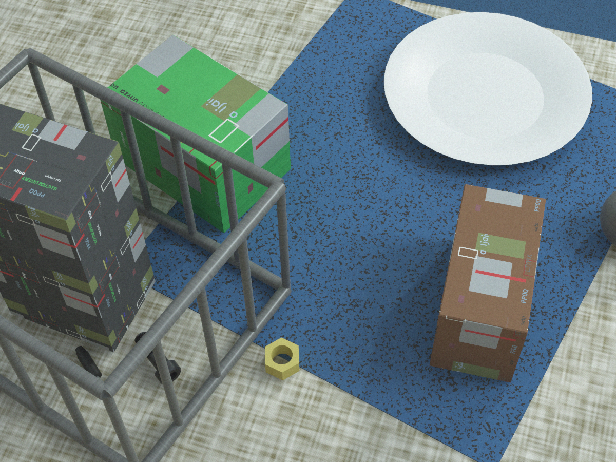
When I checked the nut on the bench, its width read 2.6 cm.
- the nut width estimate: 2.6 cm
